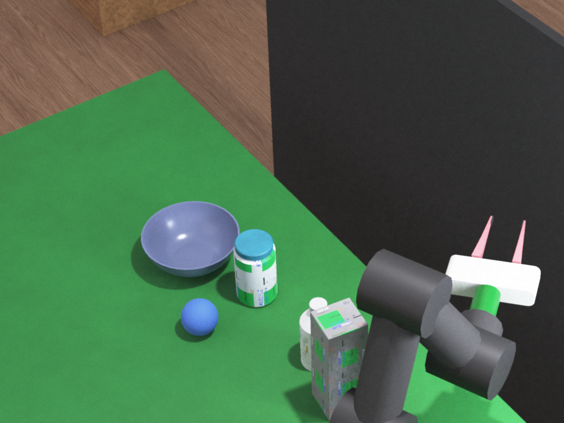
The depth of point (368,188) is 3 m.
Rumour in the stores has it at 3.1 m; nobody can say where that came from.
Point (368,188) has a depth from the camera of 3 m.
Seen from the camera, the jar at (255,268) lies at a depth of 2.4 m.
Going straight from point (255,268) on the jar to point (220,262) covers 0.1 m.
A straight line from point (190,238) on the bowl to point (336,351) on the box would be 0.5 m long.
